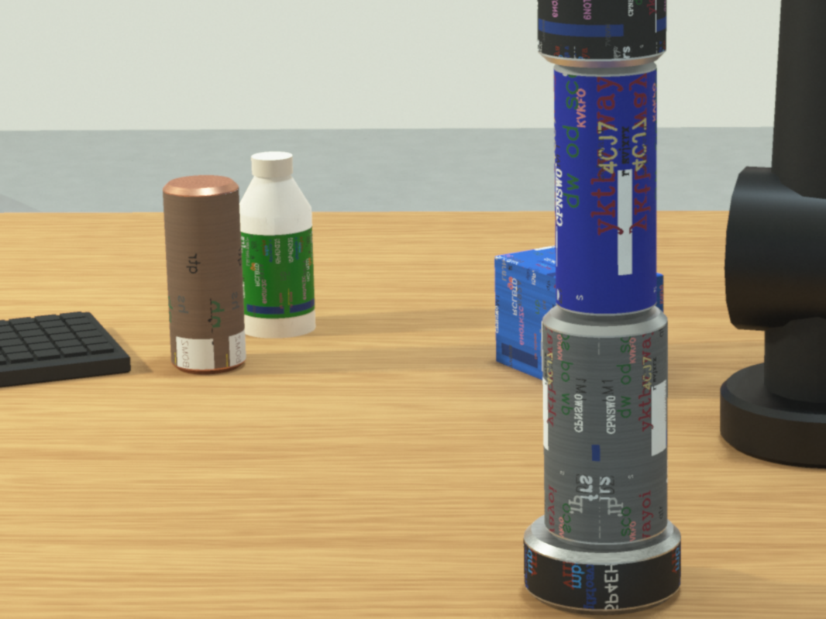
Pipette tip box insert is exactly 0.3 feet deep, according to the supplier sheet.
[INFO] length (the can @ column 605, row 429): 0.4 feet
